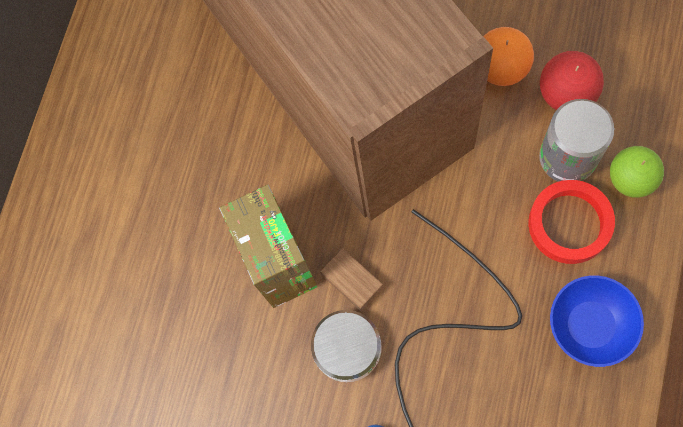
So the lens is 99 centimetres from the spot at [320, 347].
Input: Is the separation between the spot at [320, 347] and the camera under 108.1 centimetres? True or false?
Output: true
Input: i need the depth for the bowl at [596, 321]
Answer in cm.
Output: 100.3 centimetres
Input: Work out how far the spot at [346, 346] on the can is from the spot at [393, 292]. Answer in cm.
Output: 8.7 centimetres
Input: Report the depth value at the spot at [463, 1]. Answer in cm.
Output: 112.3 centimetres
